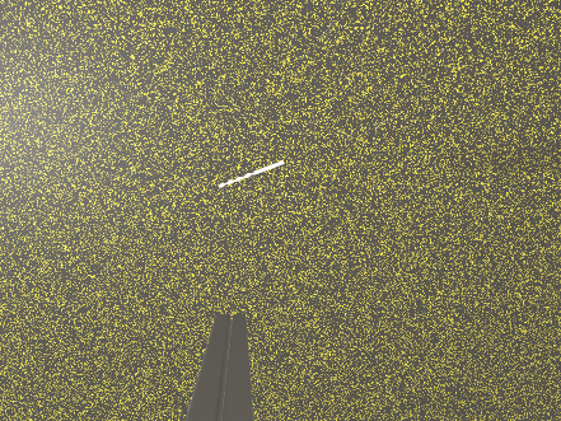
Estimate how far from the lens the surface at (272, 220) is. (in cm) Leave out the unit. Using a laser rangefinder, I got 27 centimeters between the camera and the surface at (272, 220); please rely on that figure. 27
